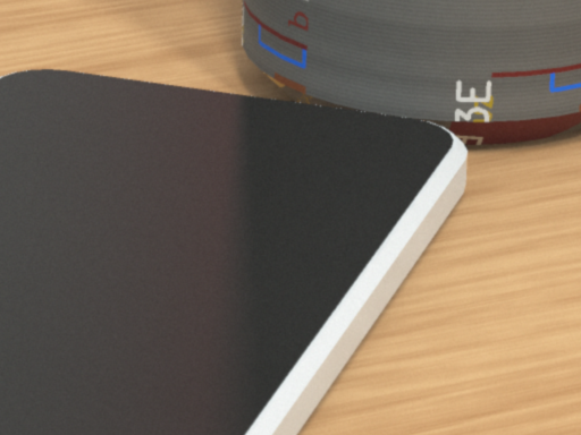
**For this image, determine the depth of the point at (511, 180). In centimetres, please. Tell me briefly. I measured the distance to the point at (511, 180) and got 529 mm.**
The depth is 52.9 cm.

